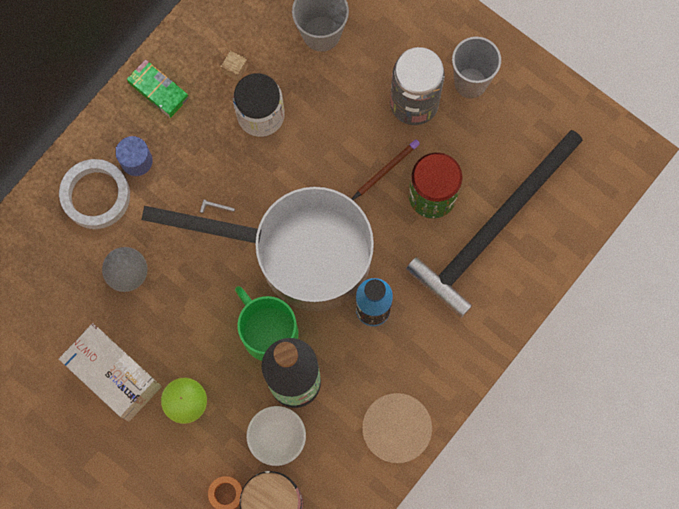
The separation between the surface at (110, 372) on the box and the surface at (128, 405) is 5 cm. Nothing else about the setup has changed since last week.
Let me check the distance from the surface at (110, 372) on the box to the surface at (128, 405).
5 cm
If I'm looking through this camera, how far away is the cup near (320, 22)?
approx. 192 cm
